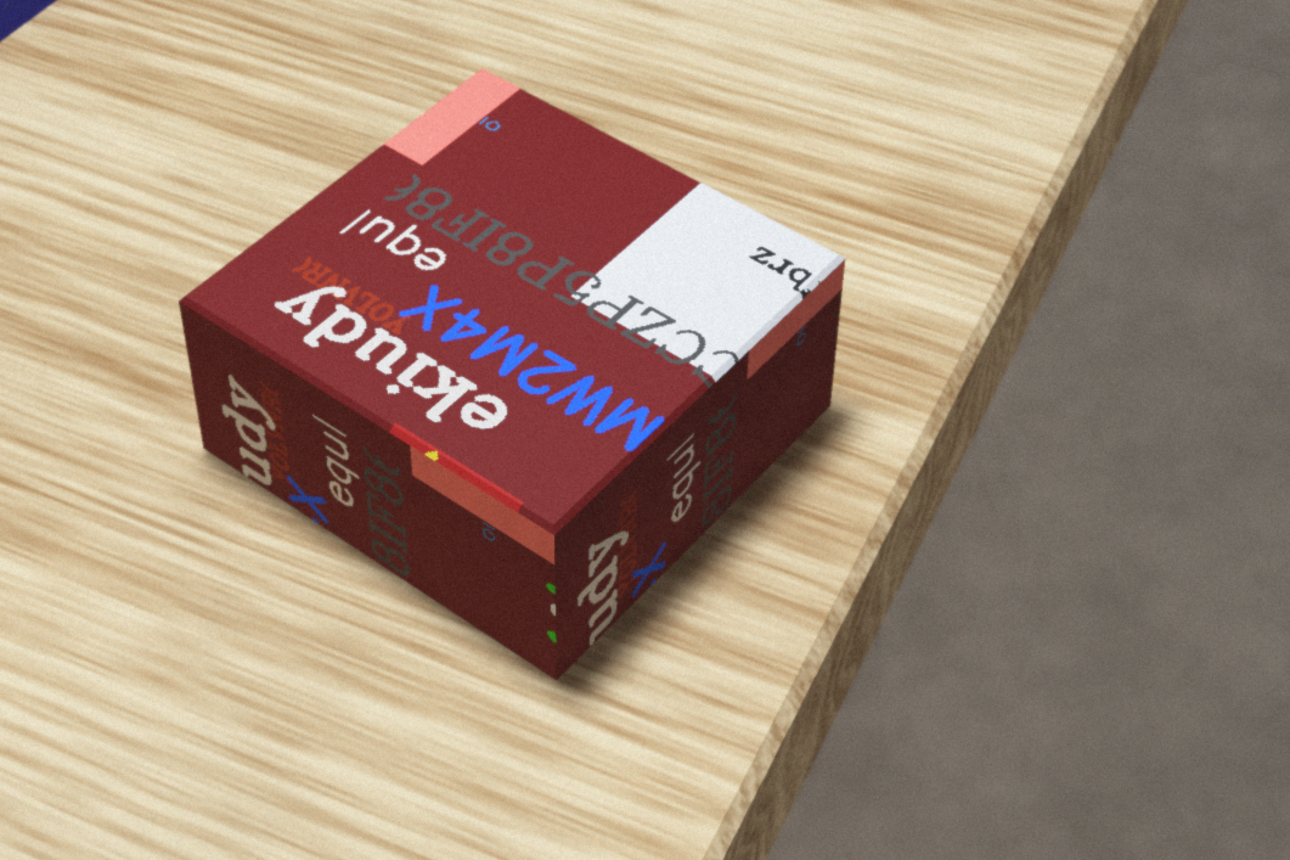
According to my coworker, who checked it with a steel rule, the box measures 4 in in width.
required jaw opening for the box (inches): 4
